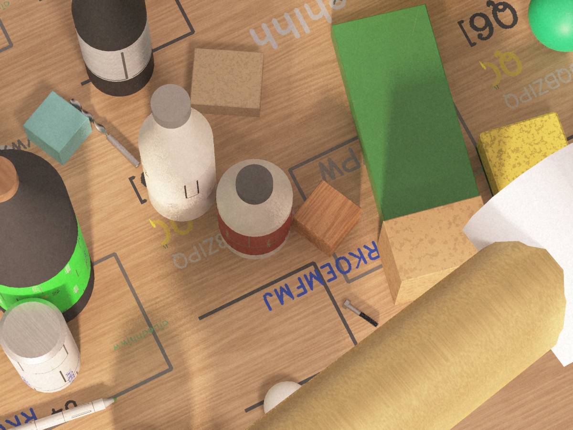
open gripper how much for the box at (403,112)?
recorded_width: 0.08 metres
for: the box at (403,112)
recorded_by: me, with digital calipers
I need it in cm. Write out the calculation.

True size = 8.0 cm (from the question)
Answer: 8.0 cm
